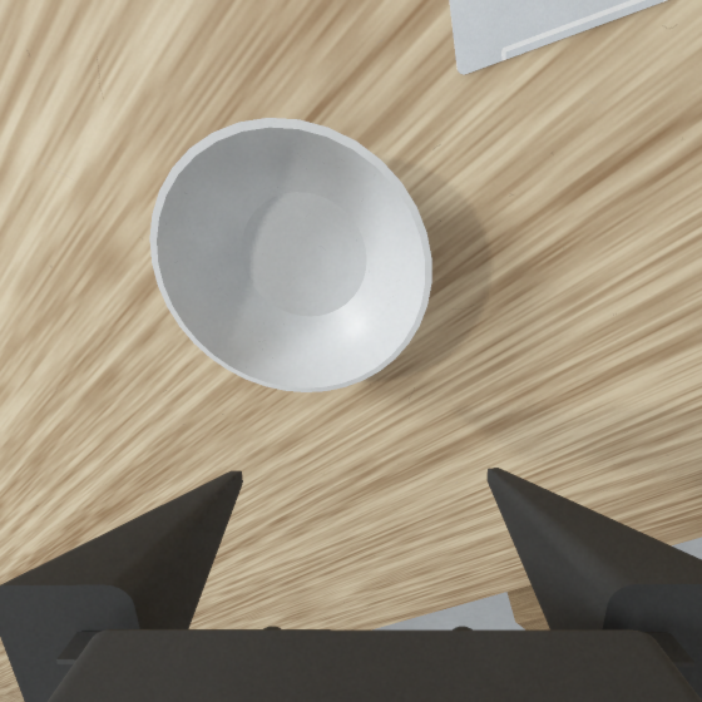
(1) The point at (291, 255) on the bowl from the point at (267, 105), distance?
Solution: Roughly 6.7cm.
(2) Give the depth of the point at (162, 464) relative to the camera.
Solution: 30.3cm.
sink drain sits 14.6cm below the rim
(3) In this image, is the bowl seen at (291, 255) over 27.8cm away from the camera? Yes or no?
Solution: No.
